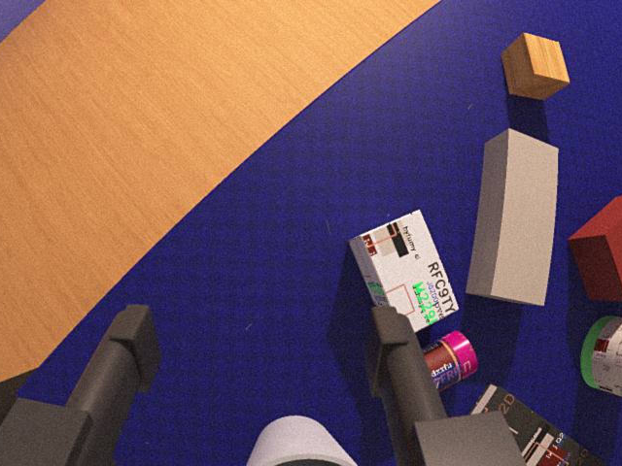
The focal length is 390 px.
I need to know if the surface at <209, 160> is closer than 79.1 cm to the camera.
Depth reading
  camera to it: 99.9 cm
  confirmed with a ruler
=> No
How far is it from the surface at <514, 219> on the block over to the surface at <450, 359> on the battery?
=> ~10.2 cm
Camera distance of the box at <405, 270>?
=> ~22.8 cm
